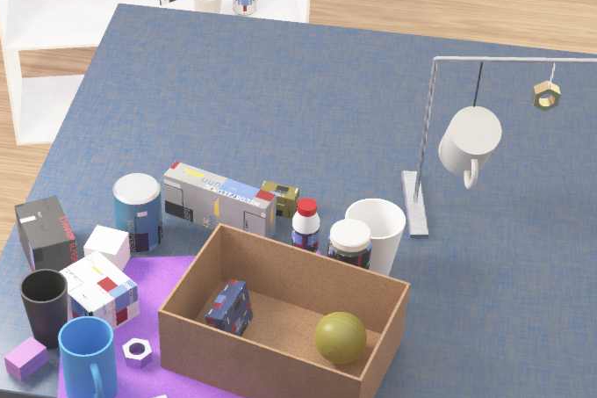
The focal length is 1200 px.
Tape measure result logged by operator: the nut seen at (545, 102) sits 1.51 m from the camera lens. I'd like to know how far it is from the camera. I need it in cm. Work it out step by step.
Distance ≈ 151.0 cm, as given
Answer: 151.0 cm
